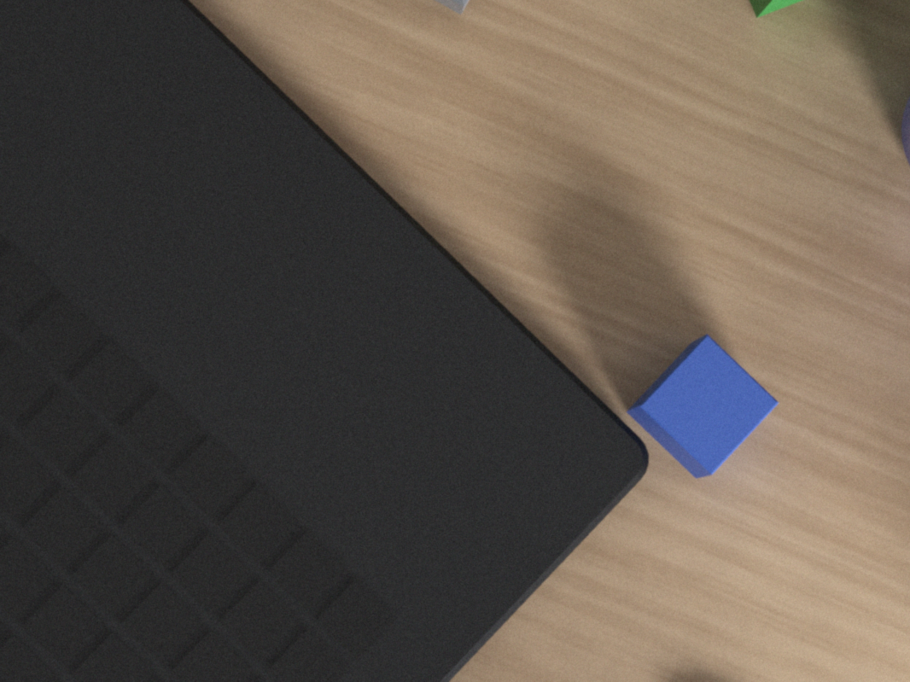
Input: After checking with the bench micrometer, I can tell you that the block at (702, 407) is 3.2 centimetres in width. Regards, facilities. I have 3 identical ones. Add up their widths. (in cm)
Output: That comes to 9.6 centimetres.
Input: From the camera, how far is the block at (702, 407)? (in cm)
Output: The distance from the camera to the block at (702, 407) is 72.2 centimetres.
